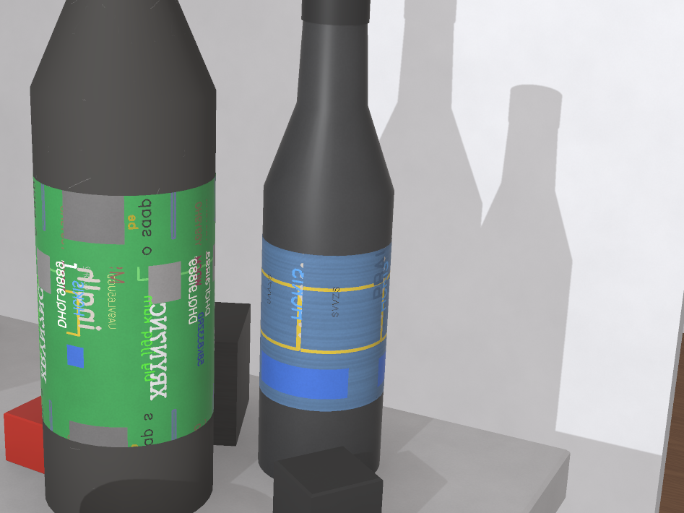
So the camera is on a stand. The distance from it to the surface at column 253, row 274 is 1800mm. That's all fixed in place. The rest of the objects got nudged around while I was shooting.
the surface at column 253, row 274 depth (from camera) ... 1800mm.
